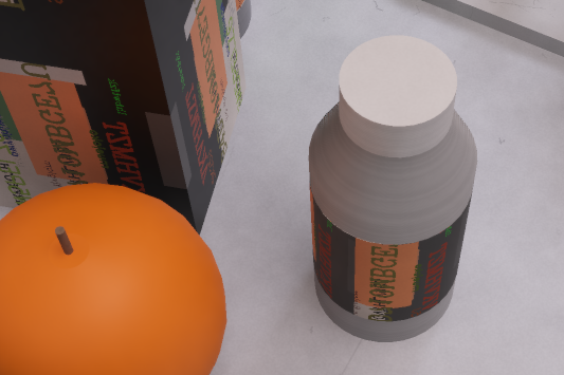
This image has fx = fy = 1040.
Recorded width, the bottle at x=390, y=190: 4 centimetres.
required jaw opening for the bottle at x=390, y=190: 4 centimetres
